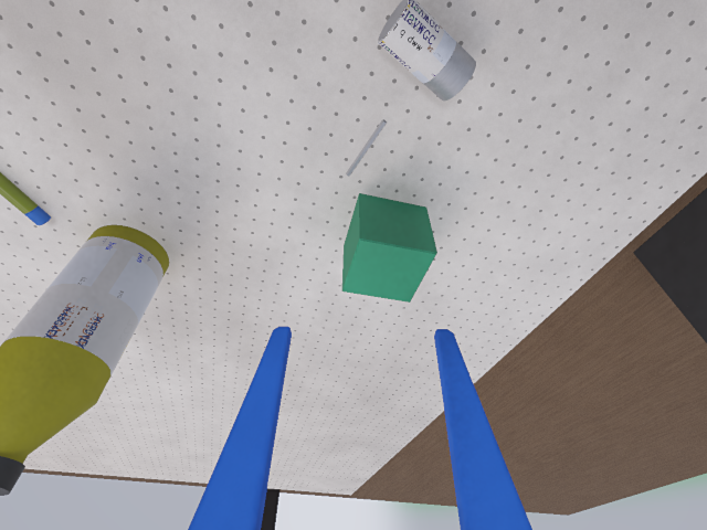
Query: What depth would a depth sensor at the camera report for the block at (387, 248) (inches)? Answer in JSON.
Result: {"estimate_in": 9.5}
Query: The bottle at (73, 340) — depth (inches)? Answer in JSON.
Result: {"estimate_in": 9}
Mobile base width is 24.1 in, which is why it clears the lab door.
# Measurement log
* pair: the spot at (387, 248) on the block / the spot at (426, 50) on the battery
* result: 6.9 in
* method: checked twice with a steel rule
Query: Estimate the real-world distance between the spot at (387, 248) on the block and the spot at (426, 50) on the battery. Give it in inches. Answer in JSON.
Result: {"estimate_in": 6.9}
